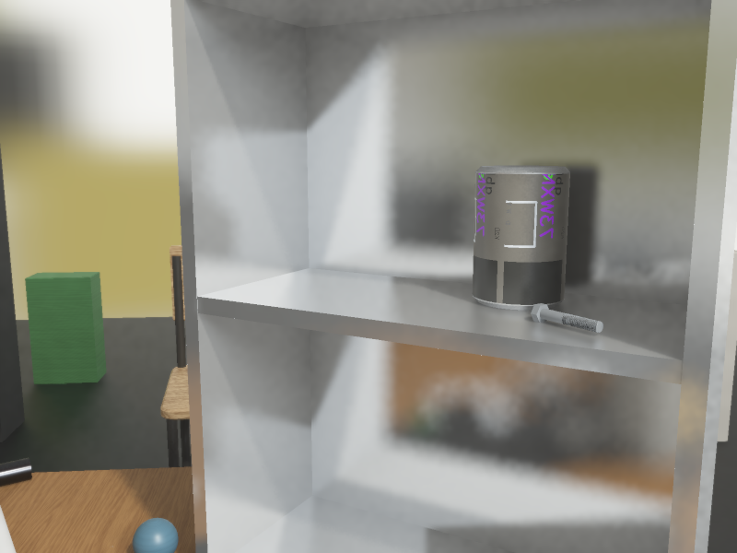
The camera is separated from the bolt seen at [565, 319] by 19.7 inches.
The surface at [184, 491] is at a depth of 33.2 inches.
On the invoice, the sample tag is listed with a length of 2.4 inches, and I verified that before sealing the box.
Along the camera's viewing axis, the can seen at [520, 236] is 21.5 inches out.
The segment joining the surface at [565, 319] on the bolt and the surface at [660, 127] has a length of 7.4 inches.
